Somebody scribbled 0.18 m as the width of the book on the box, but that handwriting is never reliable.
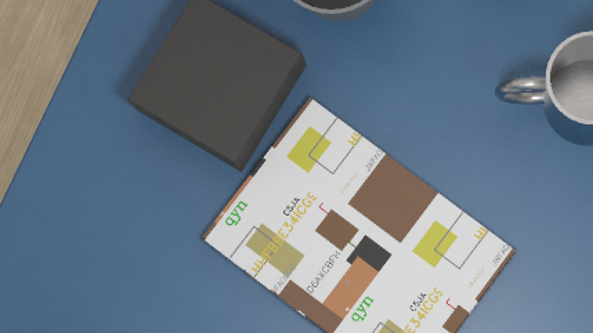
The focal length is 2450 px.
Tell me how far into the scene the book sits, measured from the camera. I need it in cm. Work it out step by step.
True size ~ 13.0 cm
Endpoints: (306, 315), (412, 174)
Apparent size = sqrt((412 - 306)**2 + (315 - 174)**2) = 176 px
Distance from the camera = focal length * true size / apparent size = 2450 * 13.0 / 176 = 181.0 cm
